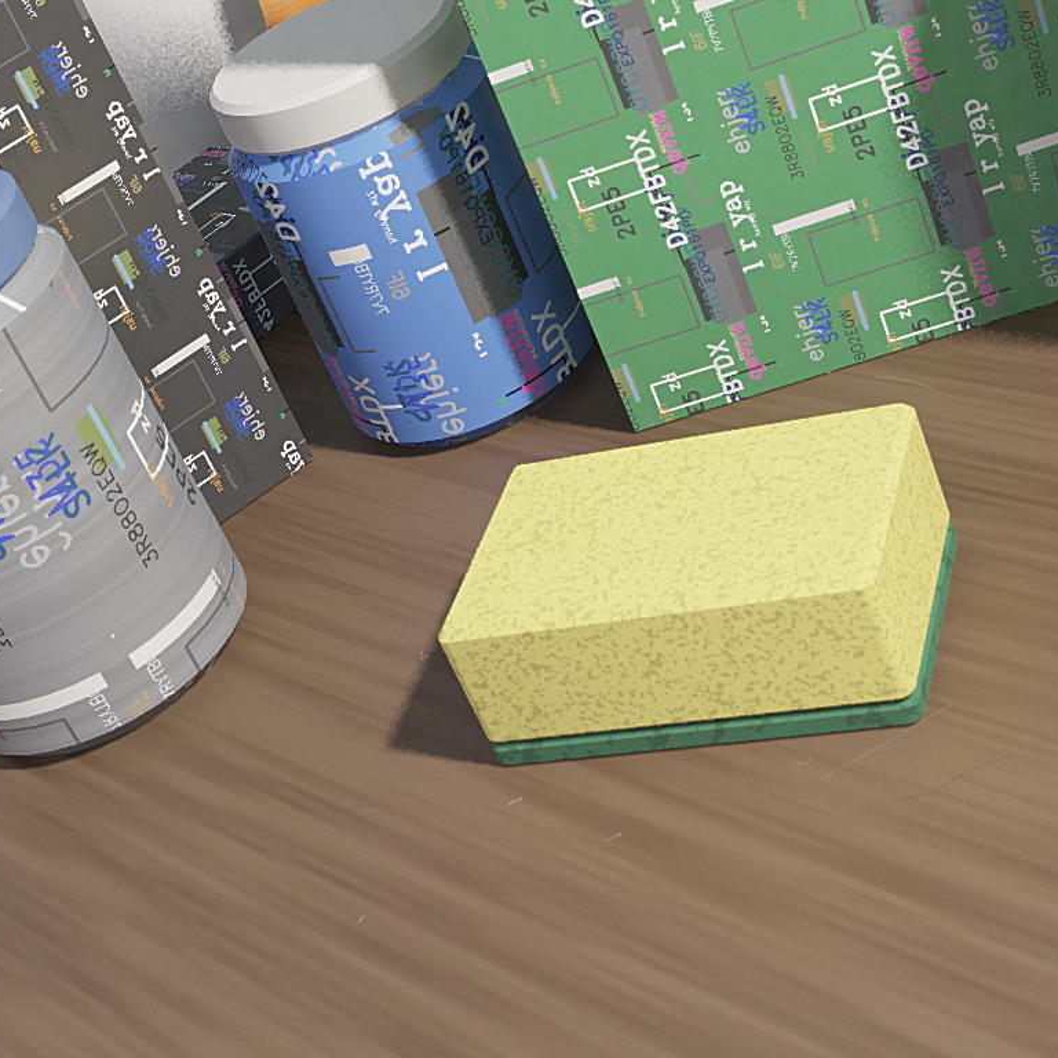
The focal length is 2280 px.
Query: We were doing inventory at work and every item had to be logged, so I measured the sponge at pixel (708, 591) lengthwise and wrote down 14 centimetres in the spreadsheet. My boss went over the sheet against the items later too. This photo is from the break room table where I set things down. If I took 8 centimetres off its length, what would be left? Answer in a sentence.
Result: It works out to 6 centimetres.
